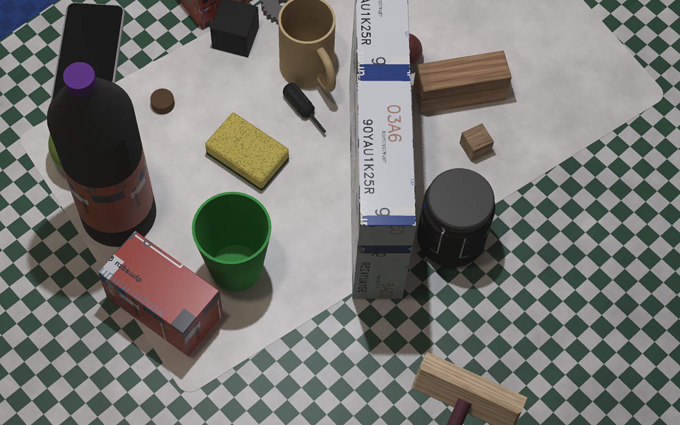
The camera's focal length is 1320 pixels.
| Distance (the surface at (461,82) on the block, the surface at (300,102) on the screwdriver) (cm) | 20 |
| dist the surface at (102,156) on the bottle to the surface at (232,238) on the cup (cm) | 24 |
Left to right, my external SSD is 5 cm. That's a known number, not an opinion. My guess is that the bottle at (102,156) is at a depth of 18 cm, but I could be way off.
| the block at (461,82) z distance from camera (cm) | 157 |
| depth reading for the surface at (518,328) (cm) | 150 |
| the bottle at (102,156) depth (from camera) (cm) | 133 |
